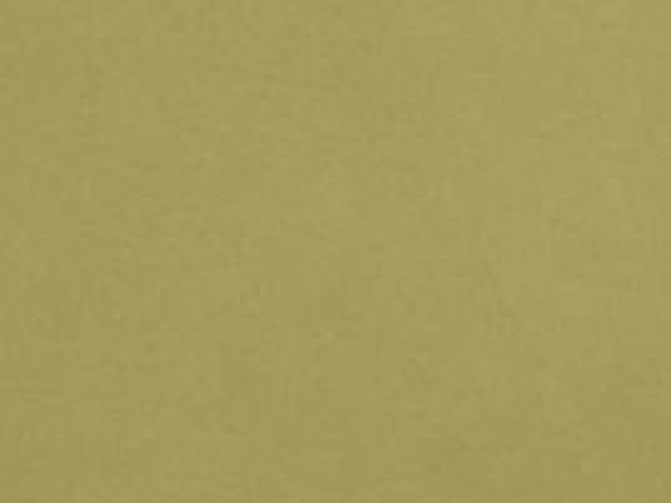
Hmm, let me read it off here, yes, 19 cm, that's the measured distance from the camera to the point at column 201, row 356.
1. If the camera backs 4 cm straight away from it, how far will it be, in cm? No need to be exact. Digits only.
23
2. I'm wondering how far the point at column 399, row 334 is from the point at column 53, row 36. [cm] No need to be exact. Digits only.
7
